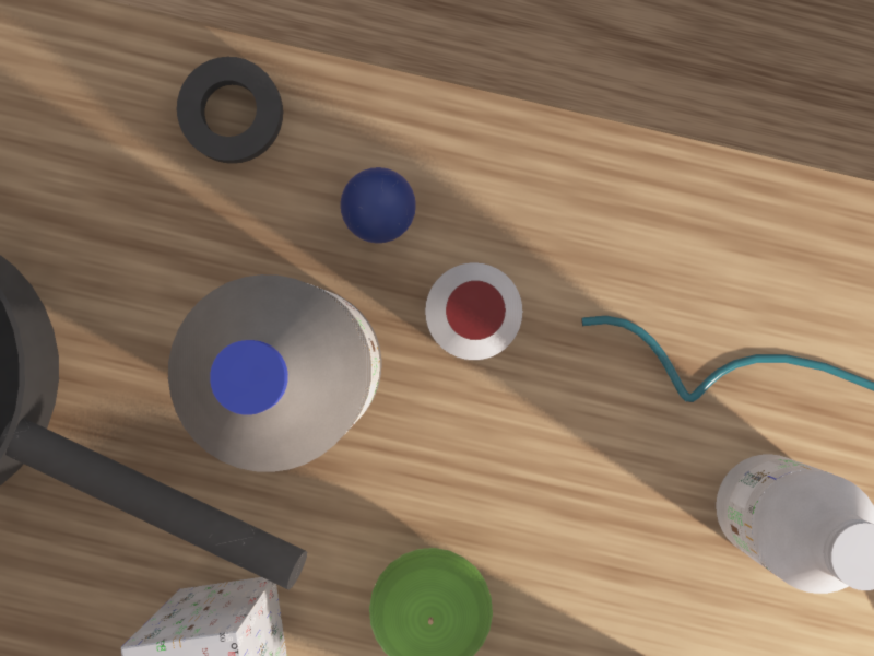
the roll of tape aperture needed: 2.3 inches
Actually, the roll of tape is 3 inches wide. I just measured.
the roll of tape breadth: 3 inches
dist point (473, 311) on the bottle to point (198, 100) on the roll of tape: 11.5 inches
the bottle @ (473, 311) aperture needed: 2.5 inches
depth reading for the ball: 49 inches
